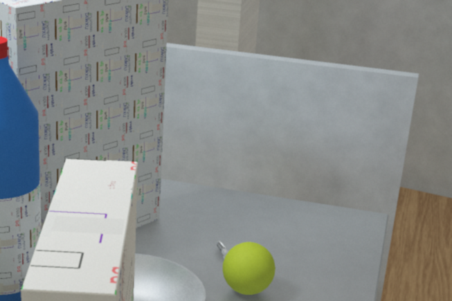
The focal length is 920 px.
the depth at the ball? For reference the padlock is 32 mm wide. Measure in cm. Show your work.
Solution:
Real size ≈ 6.1 cm
Edges: (230, 286), (267, 249)
Size in pixels = √((267 − 230)² + (286 − 249)²) = 52 px
Depth = focal length × real size ÷ size in pixels = 920 × 6.1 ÷ 52 = 107.9 cm
